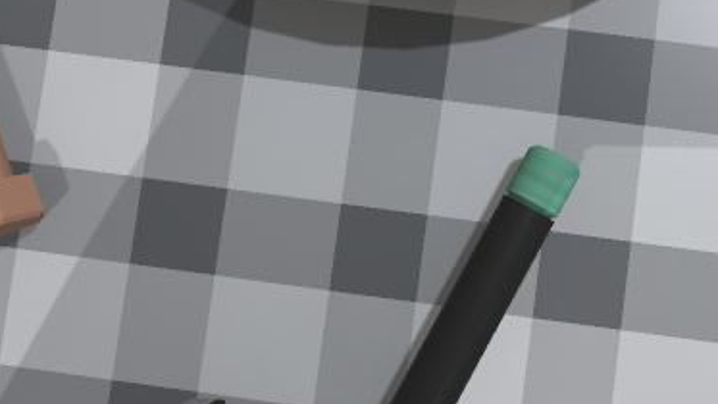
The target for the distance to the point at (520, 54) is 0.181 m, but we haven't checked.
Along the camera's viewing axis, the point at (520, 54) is 0.144 m out.
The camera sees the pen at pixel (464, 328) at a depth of 0.135 m.
